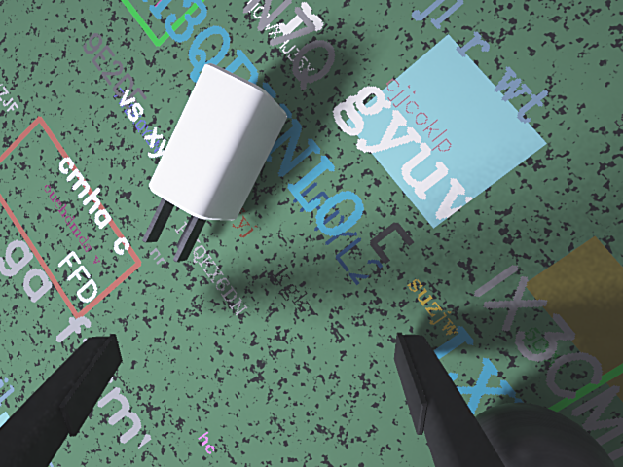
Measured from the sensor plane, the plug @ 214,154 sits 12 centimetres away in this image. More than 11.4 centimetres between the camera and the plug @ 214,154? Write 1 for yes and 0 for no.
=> 1
